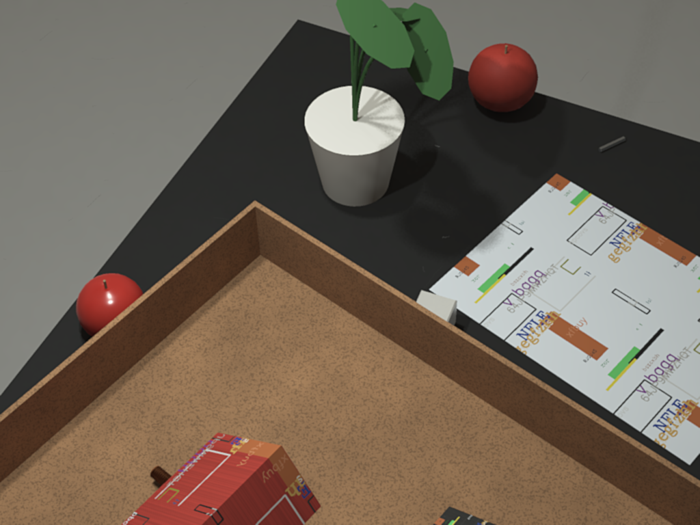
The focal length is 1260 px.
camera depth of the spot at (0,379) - 207 cm.
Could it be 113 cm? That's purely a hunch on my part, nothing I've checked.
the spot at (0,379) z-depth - 207 cm.
